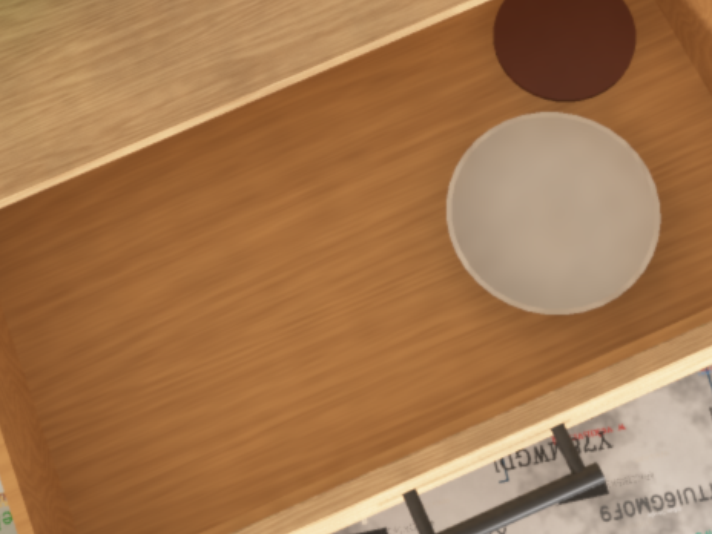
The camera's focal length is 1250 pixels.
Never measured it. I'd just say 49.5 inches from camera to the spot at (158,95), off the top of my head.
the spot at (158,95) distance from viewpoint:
26 inches
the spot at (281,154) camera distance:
30.7 inches
